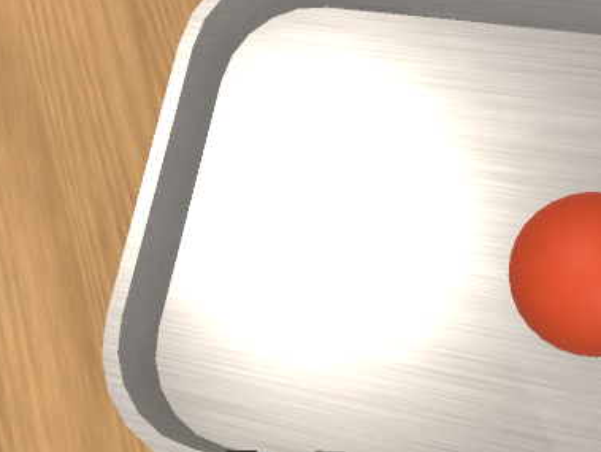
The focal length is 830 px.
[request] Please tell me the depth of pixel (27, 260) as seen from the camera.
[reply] about 265 millimeters
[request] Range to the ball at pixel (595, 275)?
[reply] about 181 millimeters
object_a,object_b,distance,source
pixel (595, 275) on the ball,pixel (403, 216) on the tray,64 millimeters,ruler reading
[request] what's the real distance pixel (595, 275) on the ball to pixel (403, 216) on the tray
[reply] 64 millimeters
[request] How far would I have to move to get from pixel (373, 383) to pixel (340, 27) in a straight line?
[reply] about 103 millimeters
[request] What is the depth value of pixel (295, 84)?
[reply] about 244 millimeters
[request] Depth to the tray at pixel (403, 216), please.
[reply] about 227 millimeters
